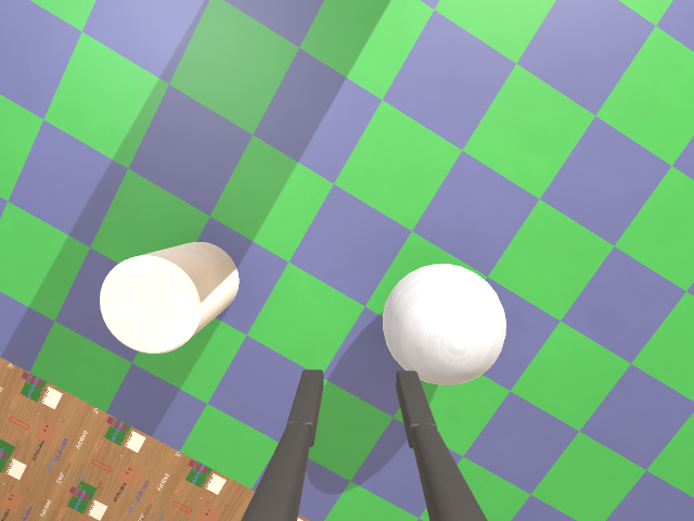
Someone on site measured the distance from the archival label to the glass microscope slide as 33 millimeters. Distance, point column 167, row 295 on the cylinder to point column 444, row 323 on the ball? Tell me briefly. 133 millimeters
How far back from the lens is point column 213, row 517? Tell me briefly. About 1114 millimeters from the camera.
